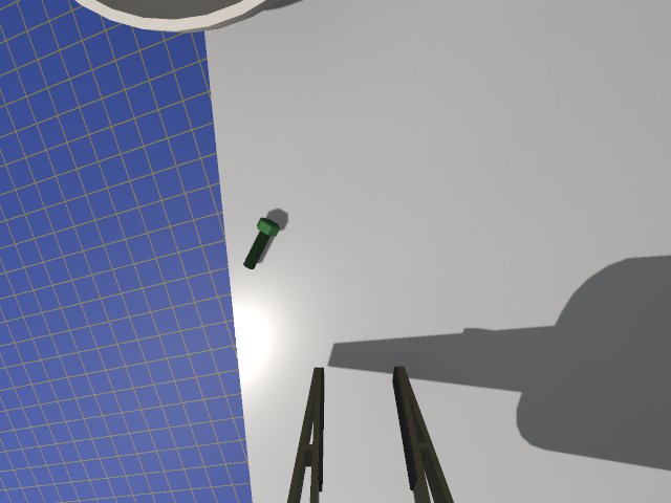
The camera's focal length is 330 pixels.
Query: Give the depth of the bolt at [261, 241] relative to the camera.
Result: 130 mm
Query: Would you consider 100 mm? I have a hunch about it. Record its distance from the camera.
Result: 130 mm
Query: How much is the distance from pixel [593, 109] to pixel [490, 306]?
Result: 75 mm
